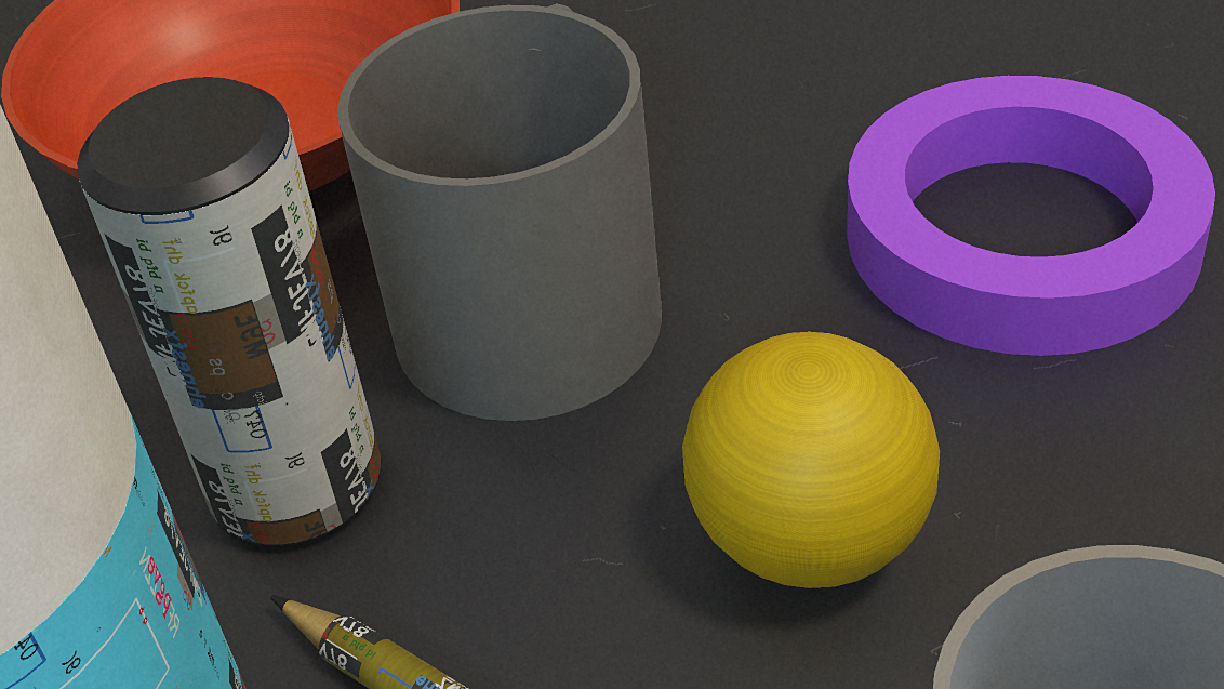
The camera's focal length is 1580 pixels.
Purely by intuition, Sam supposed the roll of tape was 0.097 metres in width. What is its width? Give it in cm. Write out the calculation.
Distance from the camera: about 49.4 cm
Edge pixels: (848, 194), (1206, 236)
Apparent span = sqrt((1206 - 848)^2 + (236 - 194)^2) = 360 px
Actual span = distance from the camera * apparent span / focal length = 49.4 * 360 / 1580 = 11.3 cm
